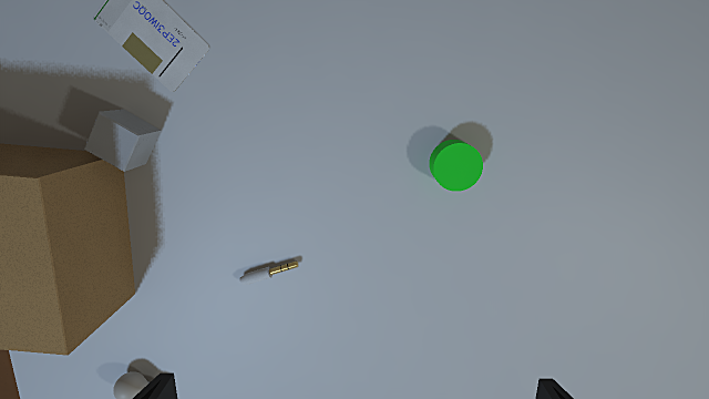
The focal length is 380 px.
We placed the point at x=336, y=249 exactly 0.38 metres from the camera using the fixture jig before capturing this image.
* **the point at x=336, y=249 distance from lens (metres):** 0.38
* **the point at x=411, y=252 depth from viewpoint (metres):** 0.379
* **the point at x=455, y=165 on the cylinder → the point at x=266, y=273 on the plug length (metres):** 0.207
